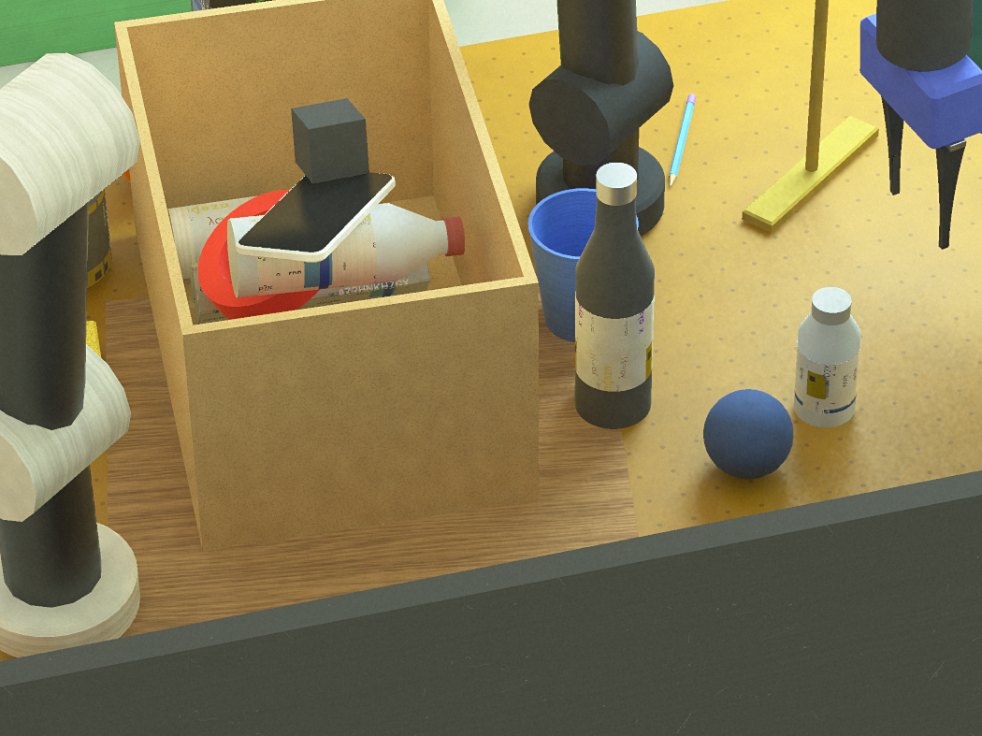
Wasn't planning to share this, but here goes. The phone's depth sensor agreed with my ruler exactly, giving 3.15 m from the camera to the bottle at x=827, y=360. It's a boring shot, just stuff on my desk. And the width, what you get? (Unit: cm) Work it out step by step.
Distance ≈ 315.0 cm (as stated)
Opposite edges: (797, 355), (859, 359)
Span in pixels = sqrt((859 - 797)^2 + (359 - 355)^2) = 62 px
Focal length ≈ 3580 px
Actual span = distance * span in pixels / focal length = 315.0 * 62 / 3580 = 5.5 cm
